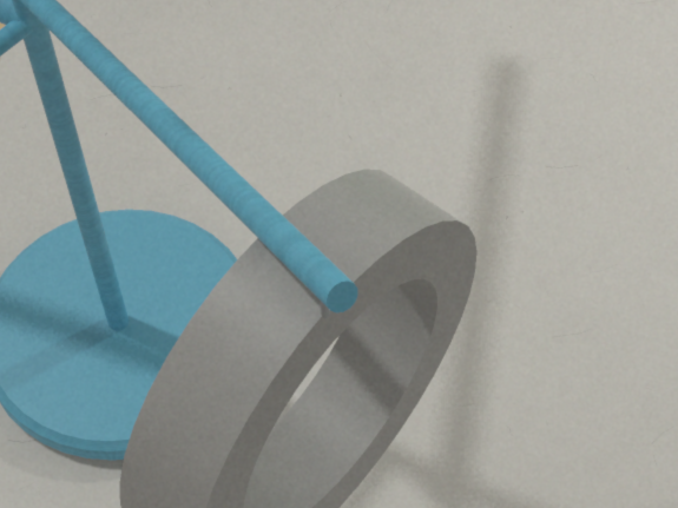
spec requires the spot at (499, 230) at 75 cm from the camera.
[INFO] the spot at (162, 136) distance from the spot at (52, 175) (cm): 32.8
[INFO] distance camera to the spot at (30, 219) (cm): 72.1
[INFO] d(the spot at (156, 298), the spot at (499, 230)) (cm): 14.7
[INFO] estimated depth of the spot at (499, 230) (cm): 71.1
